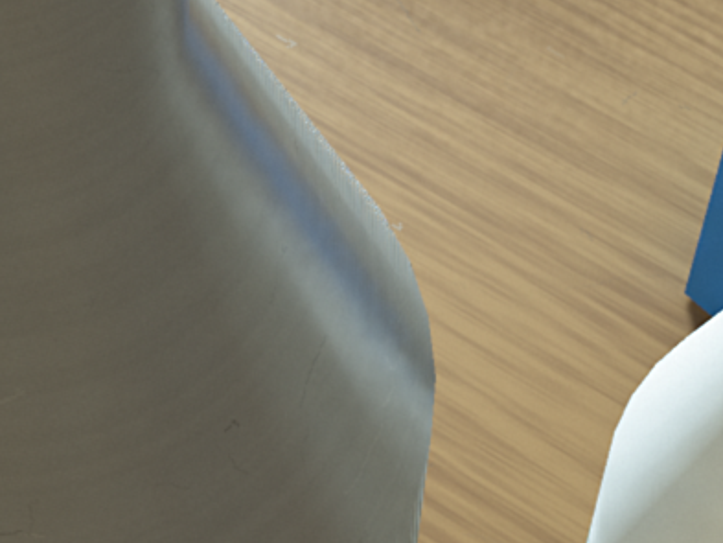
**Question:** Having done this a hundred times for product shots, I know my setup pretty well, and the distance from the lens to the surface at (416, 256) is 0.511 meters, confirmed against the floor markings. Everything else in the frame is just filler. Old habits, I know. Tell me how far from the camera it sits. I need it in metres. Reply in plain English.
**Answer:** The surface at (416, 256) is at a depth of 0.511 meters.

